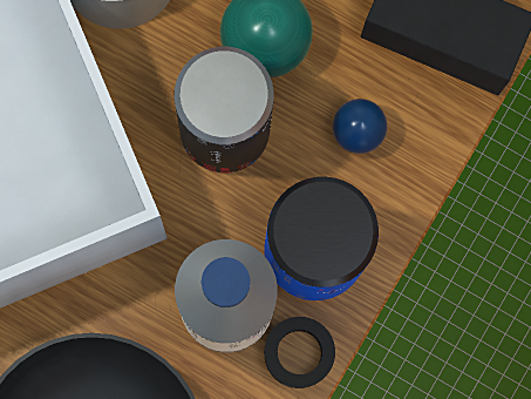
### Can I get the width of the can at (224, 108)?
about 63 millimeters

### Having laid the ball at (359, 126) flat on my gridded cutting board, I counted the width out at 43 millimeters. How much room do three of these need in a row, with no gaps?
129 millimeters

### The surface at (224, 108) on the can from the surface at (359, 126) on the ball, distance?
about 139 millimeters

